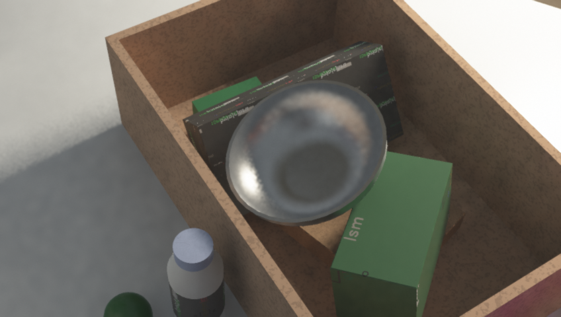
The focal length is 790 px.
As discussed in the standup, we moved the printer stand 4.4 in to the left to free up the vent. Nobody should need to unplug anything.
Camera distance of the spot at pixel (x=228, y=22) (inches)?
approximately 30 in

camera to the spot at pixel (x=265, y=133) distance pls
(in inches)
approximately 26.9 in

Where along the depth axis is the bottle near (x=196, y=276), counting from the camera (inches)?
approximately 23.4 in

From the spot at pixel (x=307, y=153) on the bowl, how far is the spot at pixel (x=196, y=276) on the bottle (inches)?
approximately 5.9 in

